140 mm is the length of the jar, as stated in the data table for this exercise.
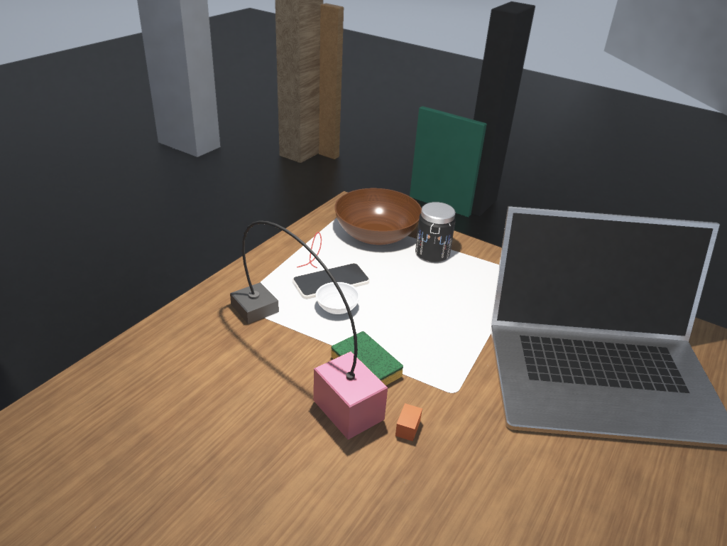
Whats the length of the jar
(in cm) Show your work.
Physical size ≈ 14.0 cm (from the question)
There's nothing to calculate: the length is 14.0 cm.
